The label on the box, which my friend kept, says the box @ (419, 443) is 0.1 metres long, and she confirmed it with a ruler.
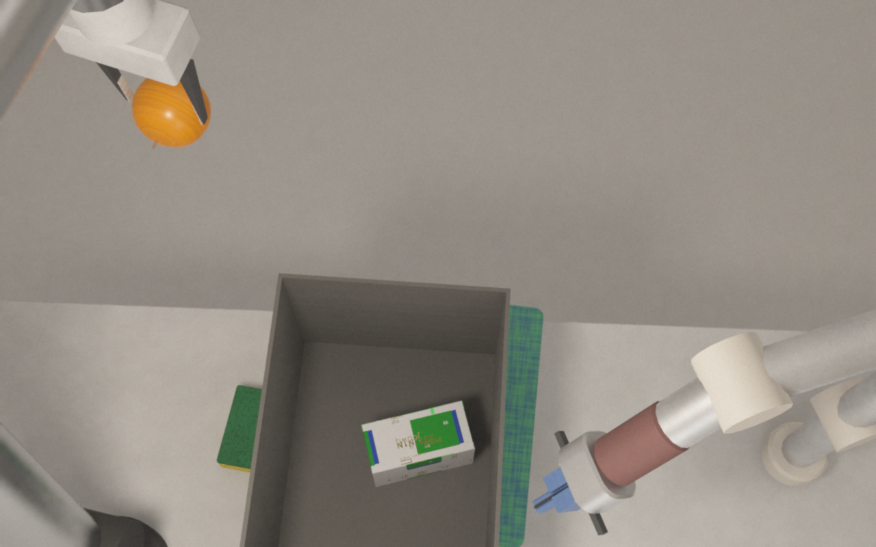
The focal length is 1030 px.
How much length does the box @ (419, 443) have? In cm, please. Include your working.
Real span ≈ 10.0 cm (from the question)
There's nothing to calculate: the length is 10.0 cm.
